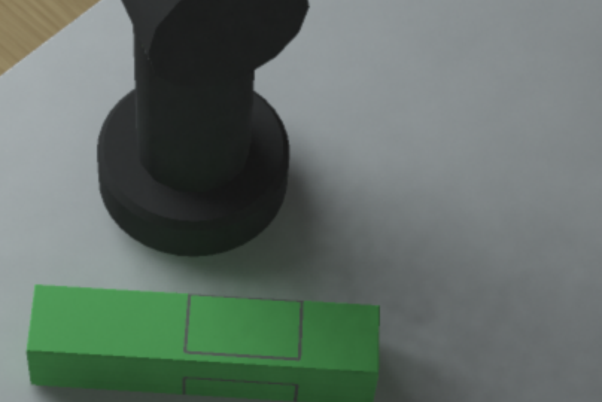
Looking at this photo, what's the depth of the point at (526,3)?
1171 mm

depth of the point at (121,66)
1128 mm

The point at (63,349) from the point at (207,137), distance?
136 mm

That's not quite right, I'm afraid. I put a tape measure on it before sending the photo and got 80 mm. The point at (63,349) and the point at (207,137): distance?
80 mm

